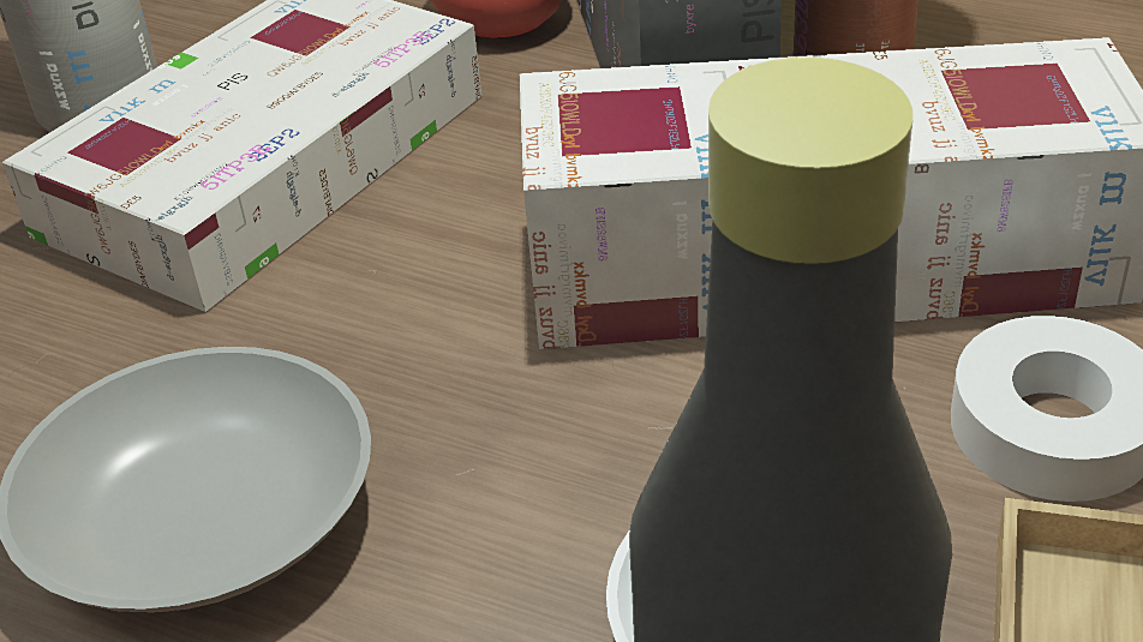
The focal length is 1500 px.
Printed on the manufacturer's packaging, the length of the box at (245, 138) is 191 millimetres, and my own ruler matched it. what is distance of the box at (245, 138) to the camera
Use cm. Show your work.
True size ≈ 19.1 cm (given)
Edge pixels: (73, 255), (457, 20)
Size in the image = √((457 - 73)² + (255 - 20)²) = 450 px
Distance from the camera = focal length × true size / size in the image = 1500 × 19.1 / 450 = 63.7 cm
